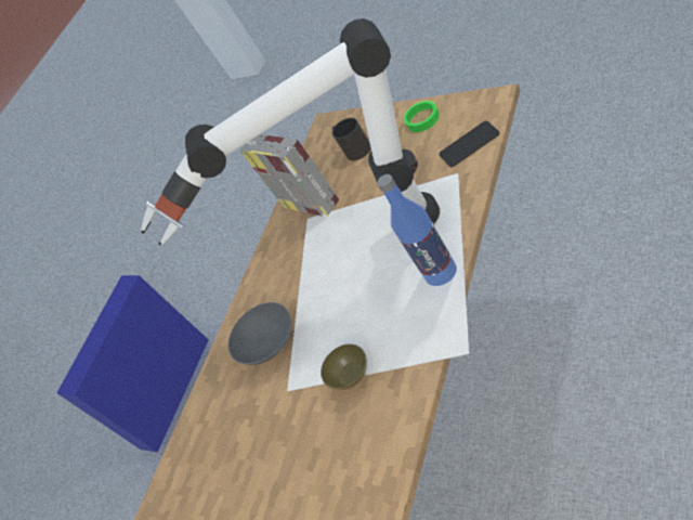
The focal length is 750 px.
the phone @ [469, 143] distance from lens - 1.84 metres
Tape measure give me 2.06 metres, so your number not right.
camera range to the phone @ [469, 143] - 2.06 metres
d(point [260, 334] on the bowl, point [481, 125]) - 0.83 metres
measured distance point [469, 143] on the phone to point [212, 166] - 0.72 metres
